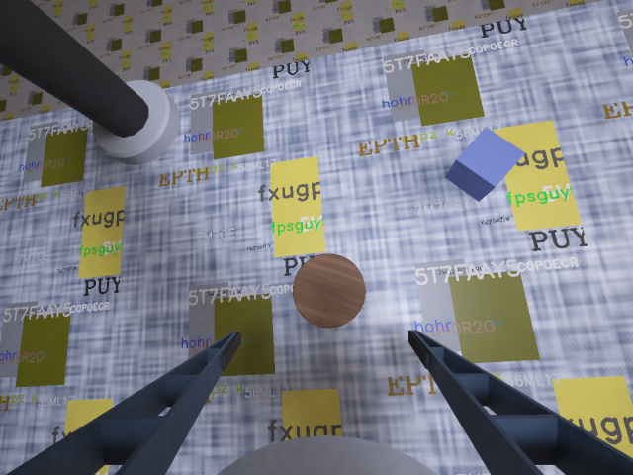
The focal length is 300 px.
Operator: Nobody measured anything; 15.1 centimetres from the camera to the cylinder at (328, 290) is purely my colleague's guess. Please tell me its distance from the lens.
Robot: Its depth is about 22.4 centimetres.
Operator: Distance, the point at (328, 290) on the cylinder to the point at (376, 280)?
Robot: roughly 5.5 centimetres
